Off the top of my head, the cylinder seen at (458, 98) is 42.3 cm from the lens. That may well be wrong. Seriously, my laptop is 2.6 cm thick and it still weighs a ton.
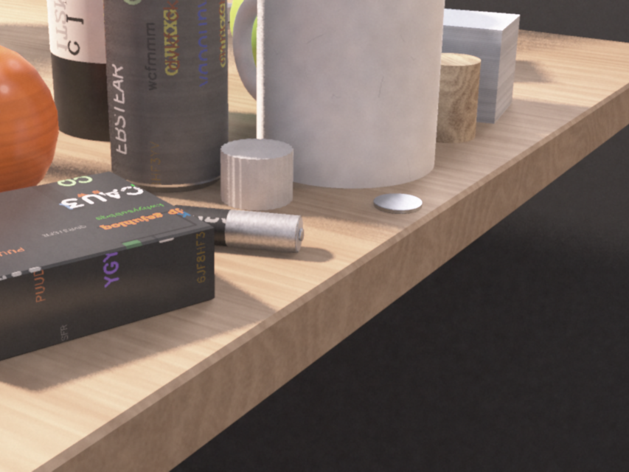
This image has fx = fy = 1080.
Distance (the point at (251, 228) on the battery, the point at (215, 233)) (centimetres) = 1.4
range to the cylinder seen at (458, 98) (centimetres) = 54.6
